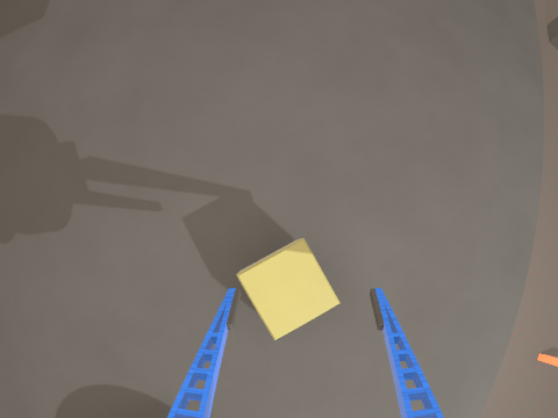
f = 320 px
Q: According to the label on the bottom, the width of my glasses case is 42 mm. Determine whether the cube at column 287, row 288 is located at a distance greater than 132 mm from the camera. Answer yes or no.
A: Yes
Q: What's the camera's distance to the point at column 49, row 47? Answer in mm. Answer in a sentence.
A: That's 214 mm.
